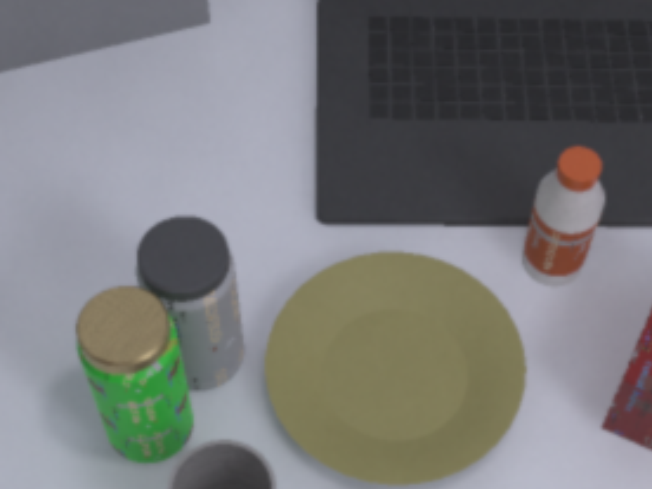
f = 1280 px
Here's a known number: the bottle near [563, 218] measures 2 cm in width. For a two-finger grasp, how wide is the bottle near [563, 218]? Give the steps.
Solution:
Real size: about 2.0 cm (given)
There's nothing to calculate: the width is 2.0 cm.
